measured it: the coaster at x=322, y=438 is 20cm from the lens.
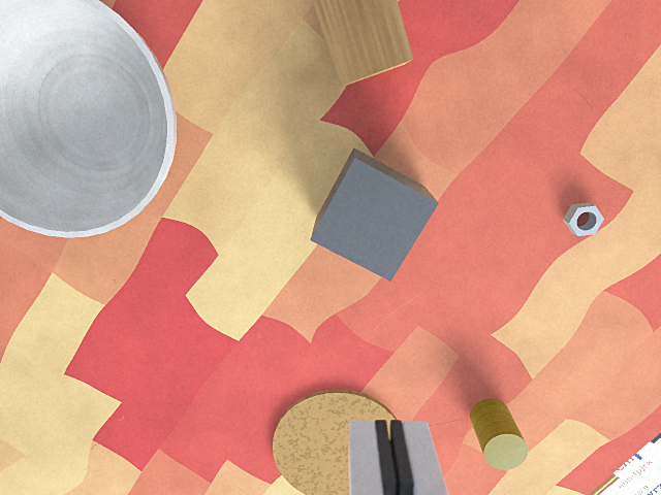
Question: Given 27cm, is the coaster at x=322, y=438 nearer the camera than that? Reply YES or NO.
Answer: YES

